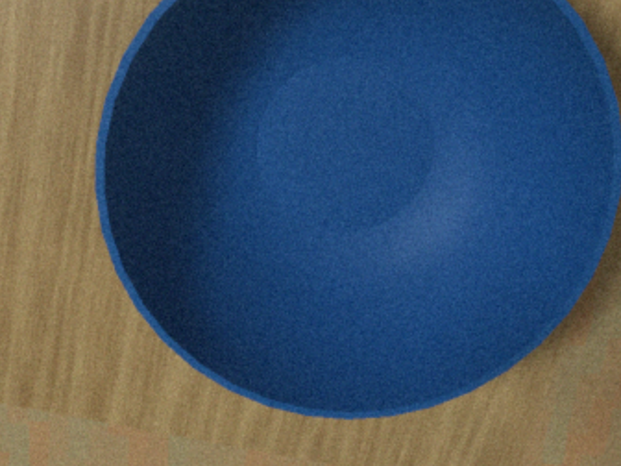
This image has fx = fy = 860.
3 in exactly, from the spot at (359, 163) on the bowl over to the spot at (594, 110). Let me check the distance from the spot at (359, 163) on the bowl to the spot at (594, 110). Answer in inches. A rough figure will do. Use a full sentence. The Euclidean distance from the spot at (359, 163) on the bowl to the spot at (594, 110) measures 3 in.
